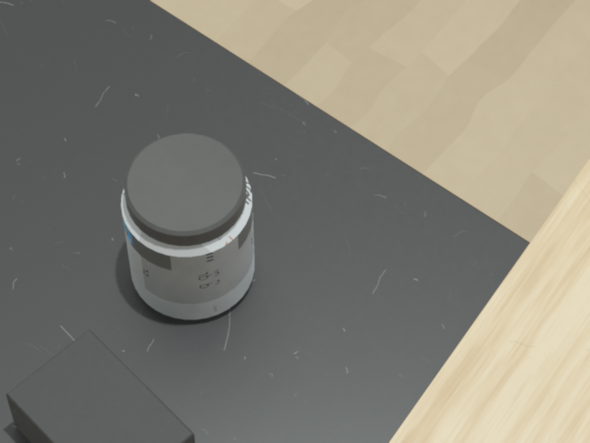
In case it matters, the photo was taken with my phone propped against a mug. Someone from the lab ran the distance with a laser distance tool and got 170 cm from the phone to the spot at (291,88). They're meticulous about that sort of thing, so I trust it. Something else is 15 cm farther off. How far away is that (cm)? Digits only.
185
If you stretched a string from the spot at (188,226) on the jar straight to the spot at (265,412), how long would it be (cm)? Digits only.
10
